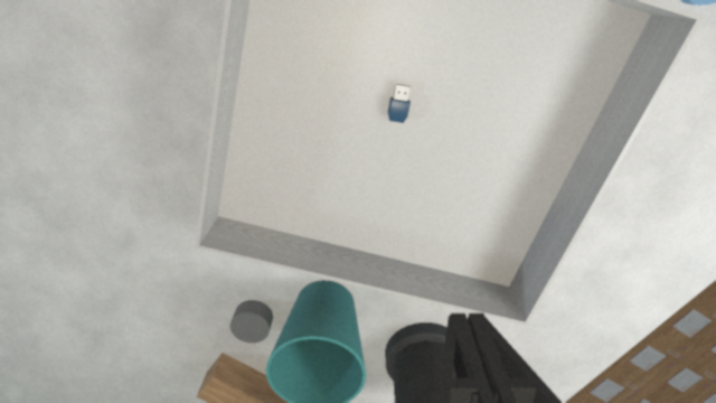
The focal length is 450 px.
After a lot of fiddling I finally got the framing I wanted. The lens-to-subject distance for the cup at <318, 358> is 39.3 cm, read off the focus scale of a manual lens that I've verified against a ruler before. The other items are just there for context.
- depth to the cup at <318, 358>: 39.3 cm
